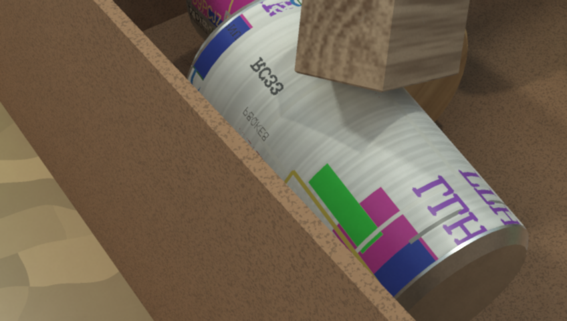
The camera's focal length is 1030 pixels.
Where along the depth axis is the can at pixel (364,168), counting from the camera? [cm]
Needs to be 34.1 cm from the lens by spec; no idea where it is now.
~32.1 cm.
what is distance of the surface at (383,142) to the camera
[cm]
~32.5 cm.
